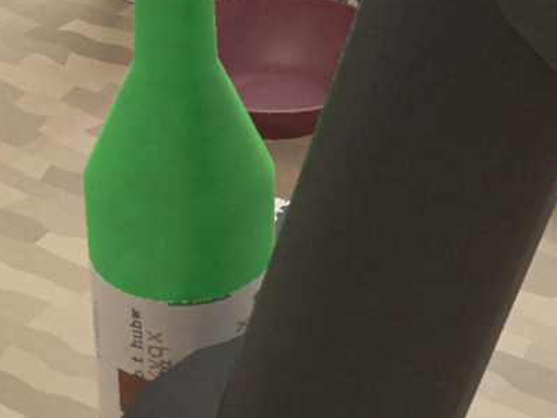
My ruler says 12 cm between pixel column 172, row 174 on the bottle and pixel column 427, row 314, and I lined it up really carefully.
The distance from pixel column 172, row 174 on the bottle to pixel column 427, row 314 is 12 cm.
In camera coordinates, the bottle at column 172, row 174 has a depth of 58.2 cm.
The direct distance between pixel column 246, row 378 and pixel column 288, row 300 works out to 3.4 cm.
